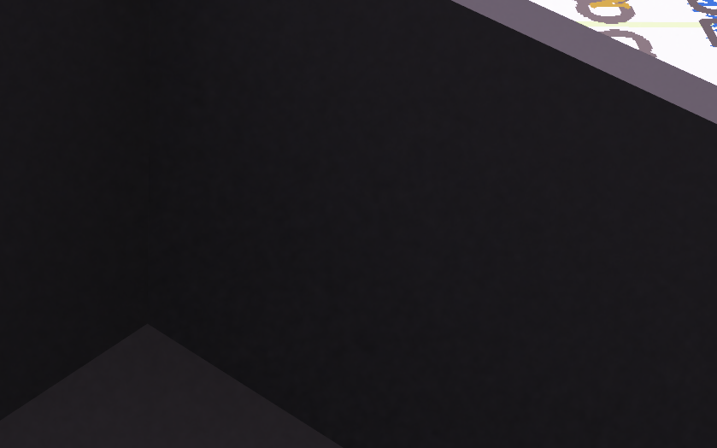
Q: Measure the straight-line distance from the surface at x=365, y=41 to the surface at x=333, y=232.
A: 46 millimetres
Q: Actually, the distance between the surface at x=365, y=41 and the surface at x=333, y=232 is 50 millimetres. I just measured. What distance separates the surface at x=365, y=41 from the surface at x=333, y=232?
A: 50 millimetres
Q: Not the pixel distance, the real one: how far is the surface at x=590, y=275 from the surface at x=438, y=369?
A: 53 millimetres
